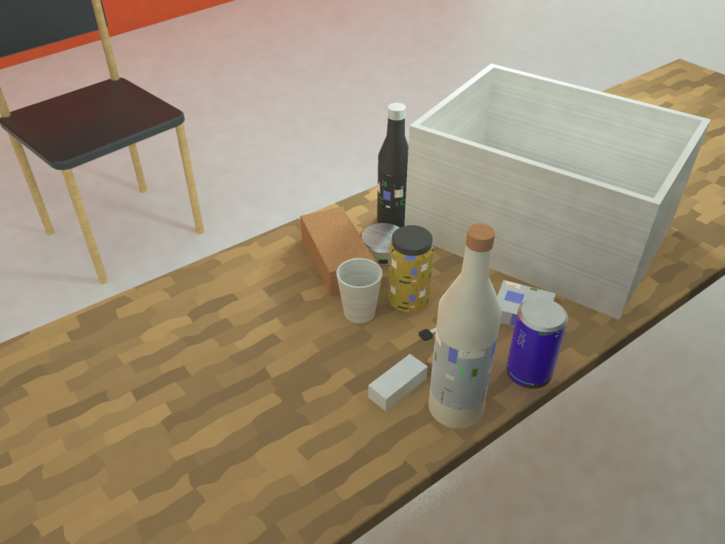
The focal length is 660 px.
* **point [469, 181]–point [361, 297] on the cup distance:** 10.4 inches
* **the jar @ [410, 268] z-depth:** 39.1 inches
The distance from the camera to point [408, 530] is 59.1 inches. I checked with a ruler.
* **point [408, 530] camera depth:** 59.1 inches
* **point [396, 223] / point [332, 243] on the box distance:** 6.4 inches
